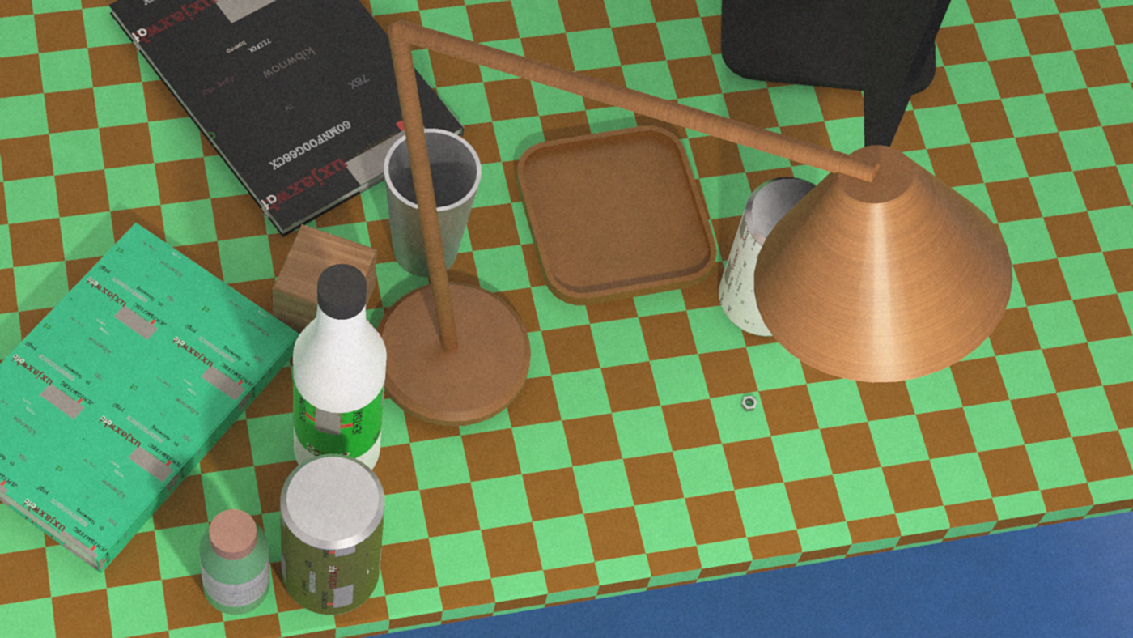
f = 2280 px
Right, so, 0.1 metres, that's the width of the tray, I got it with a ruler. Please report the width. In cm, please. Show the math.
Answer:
Physical size ~ 10.0 cm (given)
Answer: 10.0 cm
